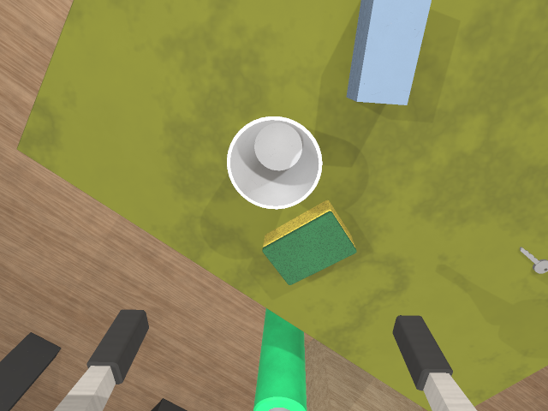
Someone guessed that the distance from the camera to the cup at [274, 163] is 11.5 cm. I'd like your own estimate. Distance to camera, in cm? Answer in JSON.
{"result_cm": 33.7}
